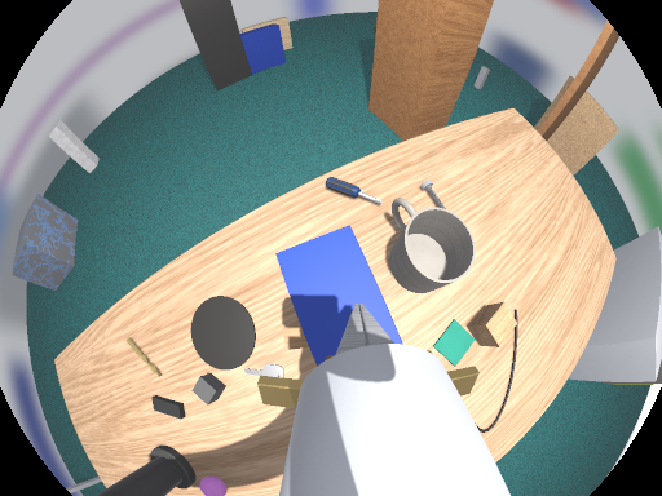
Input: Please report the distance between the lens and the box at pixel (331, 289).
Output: 22 cm
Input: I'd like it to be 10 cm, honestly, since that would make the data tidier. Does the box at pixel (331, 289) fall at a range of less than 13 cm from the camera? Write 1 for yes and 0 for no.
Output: 0
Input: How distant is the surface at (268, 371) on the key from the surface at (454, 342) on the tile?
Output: 25 cm
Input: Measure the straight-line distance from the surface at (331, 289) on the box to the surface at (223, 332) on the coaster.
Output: 17 cm
